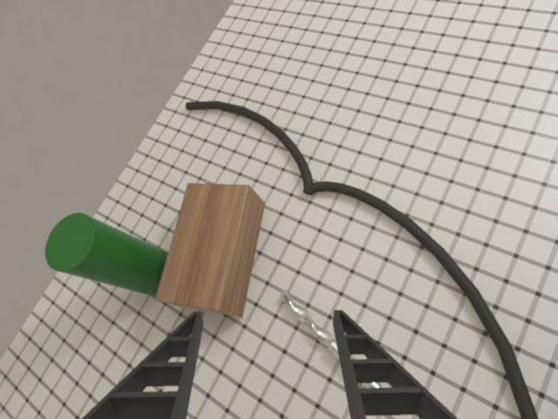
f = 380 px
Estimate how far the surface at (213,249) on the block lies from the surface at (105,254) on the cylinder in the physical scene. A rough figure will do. 0.06 m.
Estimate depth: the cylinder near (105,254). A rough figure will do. 0.2 m.
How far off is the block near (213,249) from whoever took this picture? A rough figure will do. 0.22 m.
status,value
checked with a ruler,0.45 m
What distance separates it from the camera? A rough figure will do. 0.45 m.
